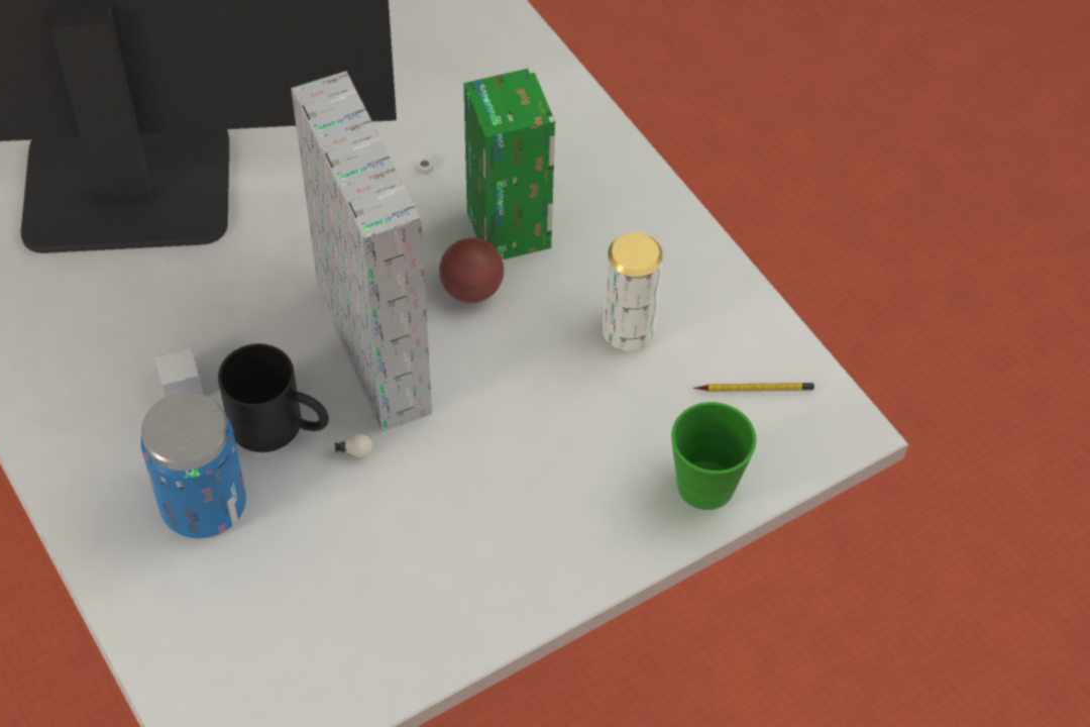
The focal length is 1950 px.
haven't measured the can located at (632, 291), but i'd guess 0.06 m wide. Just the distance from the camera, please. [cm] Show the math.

Physical size ≈ 5.2 cm
Opposite edges: (605, 289), (658, 294)
Size in the image = sqrt((658 - 605)^2 + (294 - 289)^2) = 53 px
Distance = focal length * physical size / size in the image = 1950 * 5.2 / 53 = 191.3 cm
